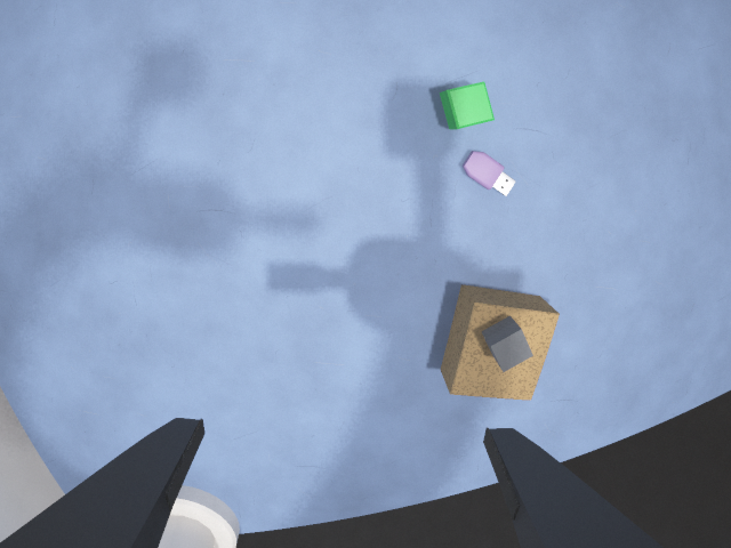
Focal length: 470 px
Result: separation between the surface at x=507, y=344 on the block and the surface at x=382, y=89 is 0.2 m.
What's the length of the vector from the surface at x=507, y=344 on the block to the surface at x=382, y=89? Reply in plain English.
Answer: That's given as 0.2 m.
